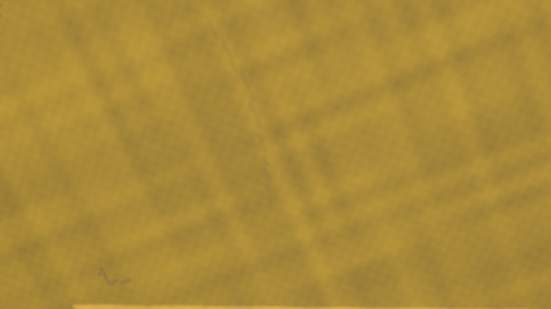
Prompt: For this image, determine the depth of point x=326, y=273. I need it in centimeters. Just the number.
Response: 10.5

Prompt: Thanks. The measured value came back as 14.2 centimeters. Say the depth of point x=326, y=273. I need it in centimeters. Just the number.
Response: 14.2

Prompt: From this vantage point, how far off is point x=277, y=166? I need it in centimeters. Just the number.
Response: 13.6

